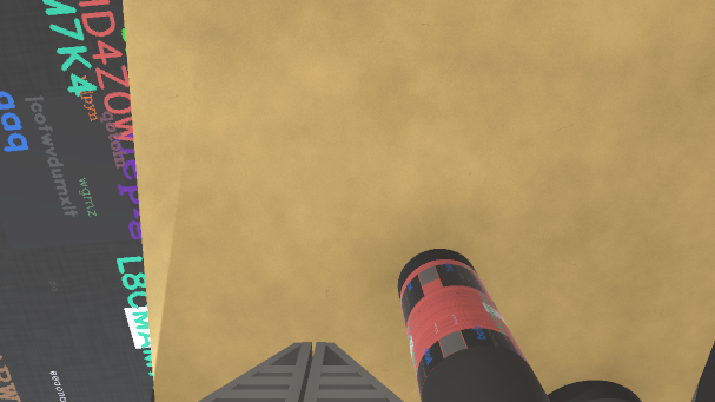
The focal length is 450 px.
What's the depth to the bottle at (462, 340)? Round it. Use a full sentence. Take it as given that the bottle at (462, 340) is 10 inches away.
The camera depth at the bottle at (462, 340) is 10 inches.
